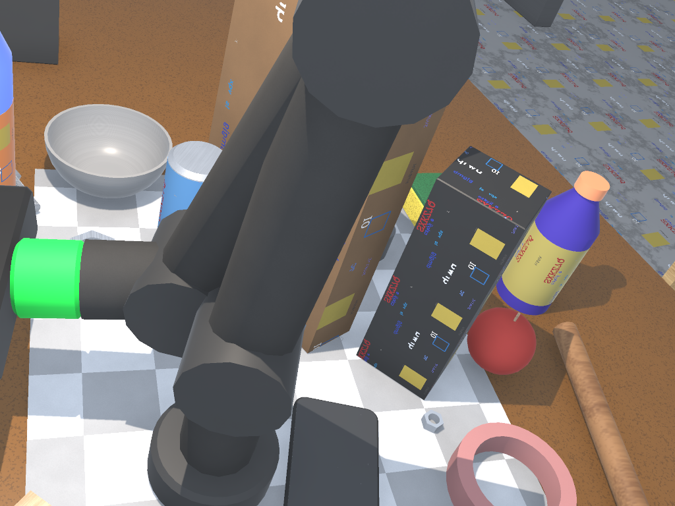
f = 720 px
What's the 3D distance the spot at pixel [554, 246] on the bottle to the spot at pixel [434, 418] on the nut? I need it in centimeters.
Approximately 21.5cm
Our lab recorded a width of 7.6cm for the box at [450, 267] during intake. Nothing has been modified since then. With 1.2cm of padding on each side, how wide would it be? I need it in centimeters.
10cm
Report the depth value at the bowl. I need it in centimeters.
Approximately 76.9cm
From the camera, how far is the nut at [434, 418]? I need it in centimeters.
Approximately 63.5cm
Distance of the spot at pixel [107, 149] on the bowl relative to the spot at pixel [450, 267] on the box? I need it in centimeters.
Approximately 40.9cm
